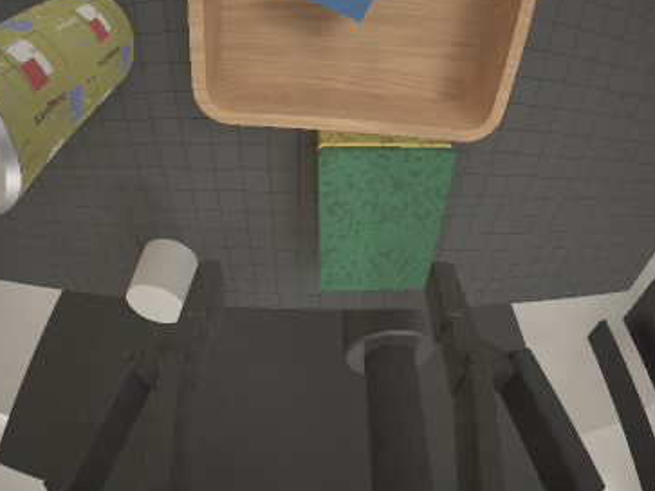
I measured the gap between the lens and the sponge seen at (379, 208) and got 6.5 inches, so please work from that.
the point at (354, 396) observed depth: 16.3 inches
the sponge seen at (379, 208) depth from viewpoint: 6.5 inches
